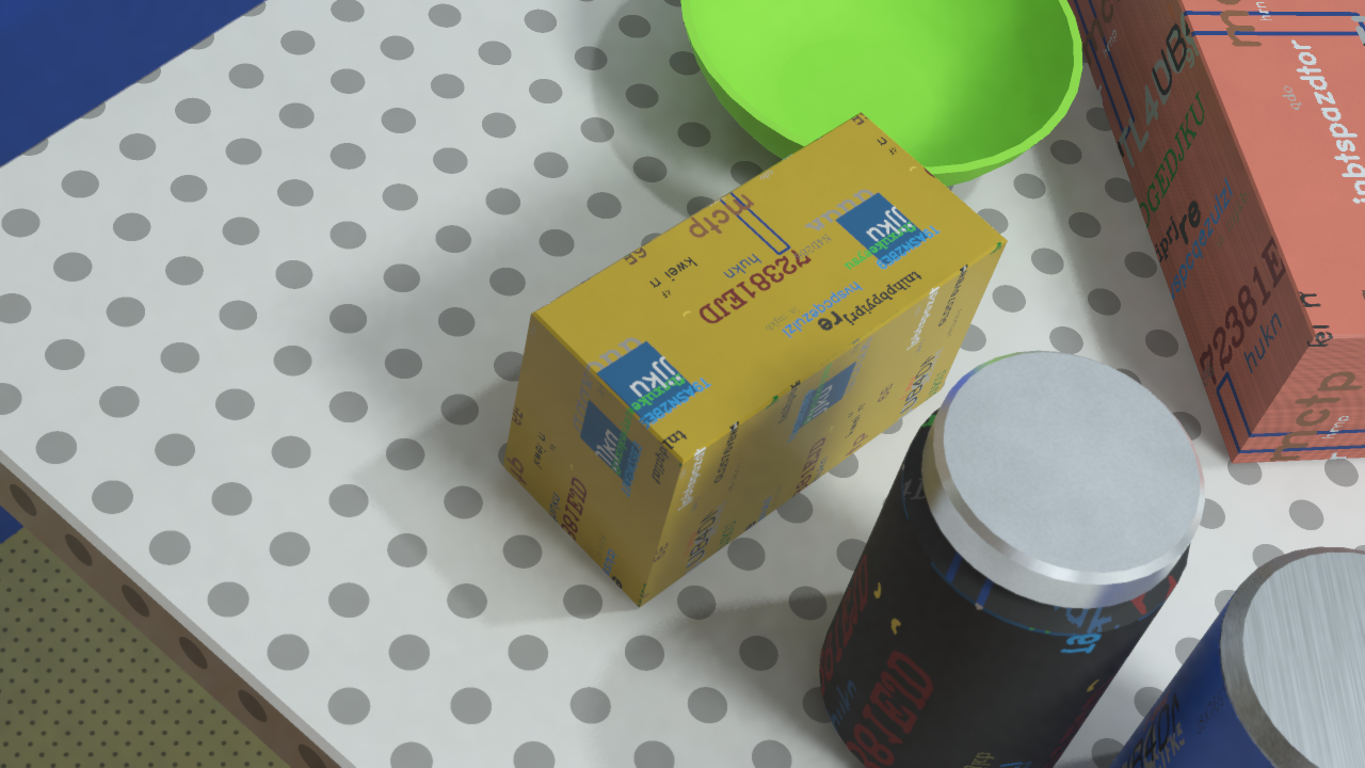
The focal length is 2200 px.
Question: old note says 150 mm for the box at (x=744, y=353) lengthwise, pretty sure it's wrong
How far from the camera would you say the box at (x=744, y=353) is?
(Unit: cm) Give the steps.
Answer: True span ≈ 15.0 cm
Endpoints: (534, 497), (954, 193)
Span in the image = √((954 − 534)² + (497 − 193)²) = 518 px
Distance from the camera = focal length × true span / span in the image = 2200 × 15.0 / 518 = 63.7 cm
